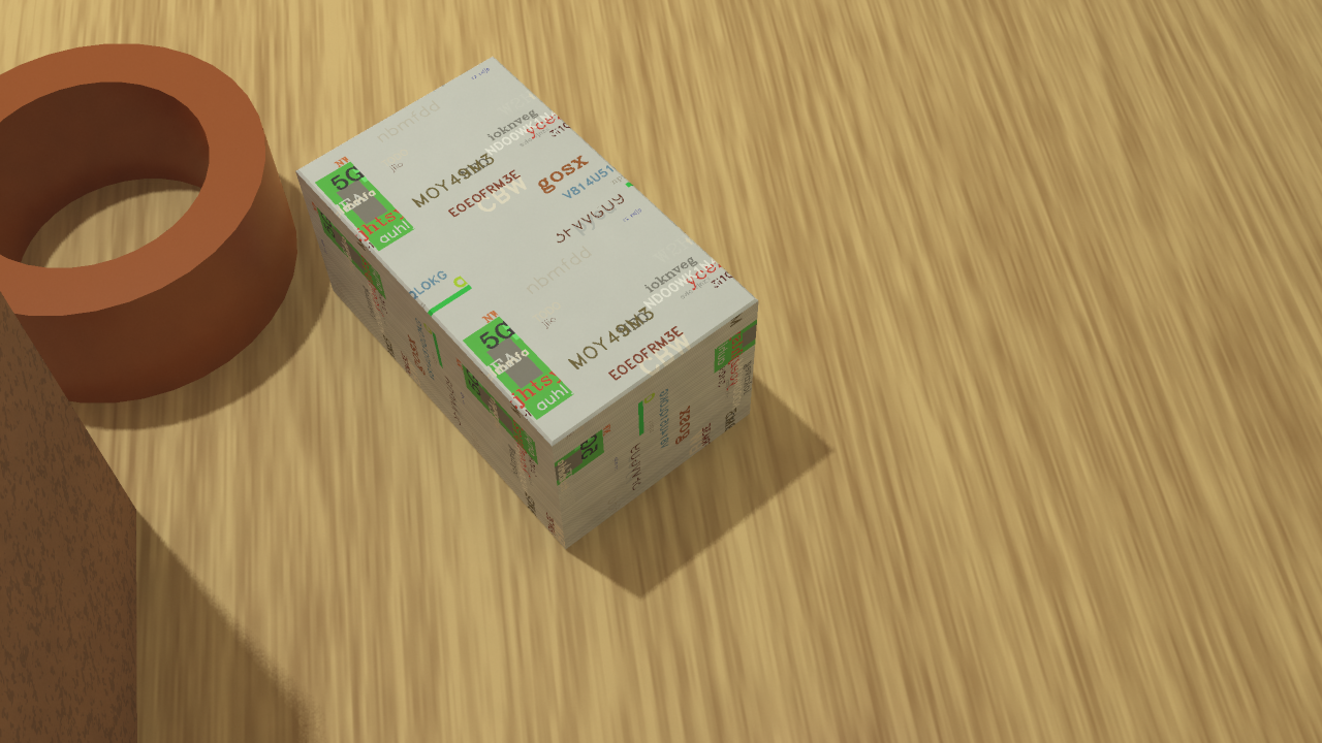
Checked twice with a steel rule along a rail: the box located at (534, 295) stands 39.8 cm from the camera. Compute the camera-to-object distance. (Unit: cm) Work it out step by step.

Depth = 39.8 cm (from the question)
Answer: 39.8 cm
